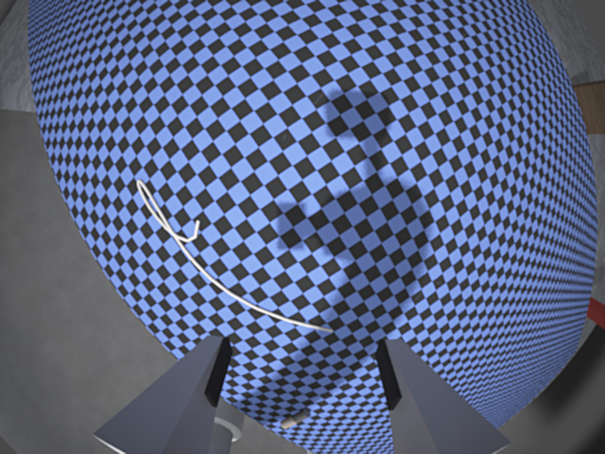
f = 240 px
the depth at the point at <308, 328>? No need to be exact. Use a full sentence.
The depth at the point at <308, 328> is 23 centimetres.

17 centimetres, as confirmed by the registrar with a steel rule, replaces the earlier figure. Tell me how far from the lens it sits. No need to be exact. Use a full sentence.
The depth at the point at <308, 328> is 17 centimetres.

